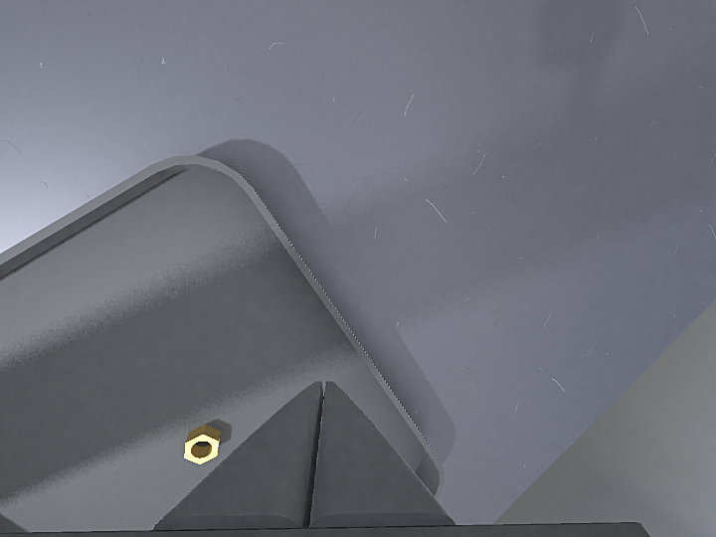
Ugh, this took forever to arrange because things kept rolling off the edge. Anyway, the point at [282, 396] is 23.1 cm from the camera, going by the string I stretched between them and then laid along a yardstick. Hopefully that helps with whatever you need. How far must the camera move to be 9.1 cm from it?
That would be 14 cm.
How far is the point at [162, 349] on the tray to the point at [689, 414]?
The distance from the point at [162, 349] on the tray to the point at [689, 414] is 221.1 cm.
